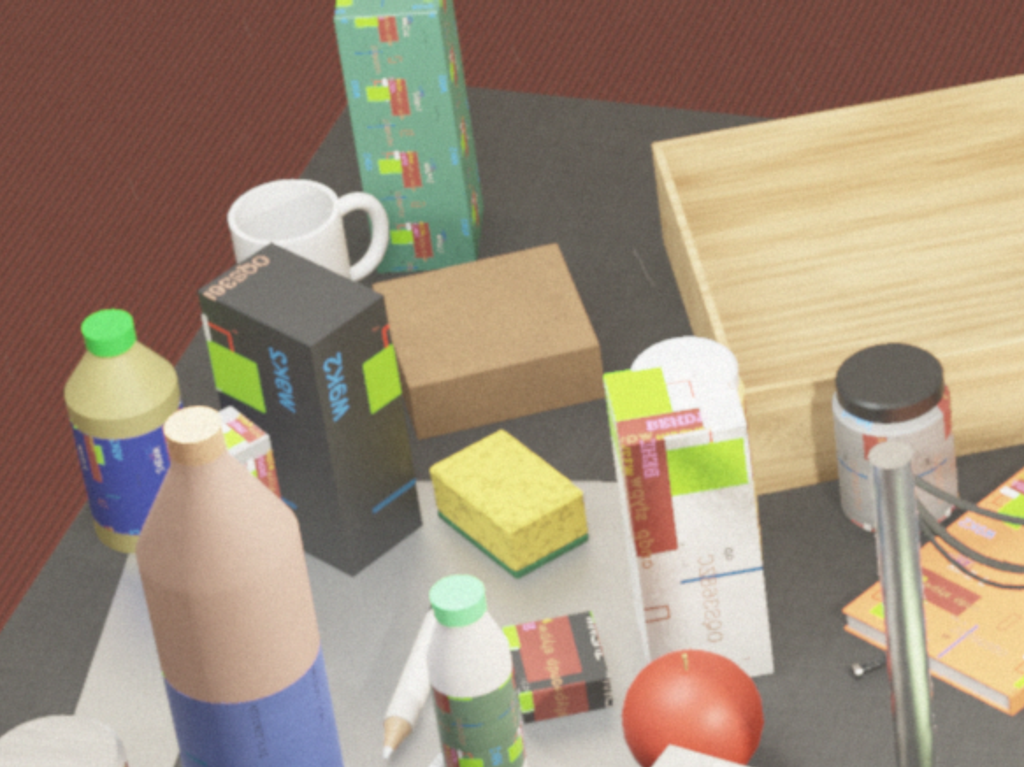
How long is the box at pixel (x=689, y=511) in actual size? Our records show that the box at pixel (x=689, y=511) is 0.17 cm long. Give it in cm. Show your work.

0.17 cm can't be right, so I'll go by the picture.
Distance ~ 266.9 cm
Edges: (669, 364), (708, 651)
Size in the image = sqrt((708 - 669)**2 + (651 - 364)**2) = 290 px
Focal length ~ 4640 px
True size = distance * size in the image / focal length = 266.9 * 290 / 4640 = 16.7 cm
